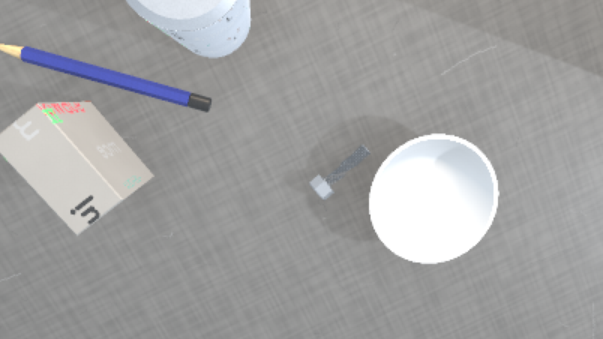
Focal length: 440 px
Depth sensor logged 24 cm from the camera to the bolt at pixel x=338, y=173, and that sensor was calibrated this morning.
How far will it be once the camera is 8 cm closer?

16 cm.

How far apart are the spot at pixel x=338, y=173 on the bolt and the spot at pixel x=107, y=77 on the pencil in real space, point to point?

Around 13 cm.

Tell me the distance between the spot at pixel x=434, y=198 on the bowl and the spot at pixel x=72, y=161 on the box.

Around 18.8 cm.

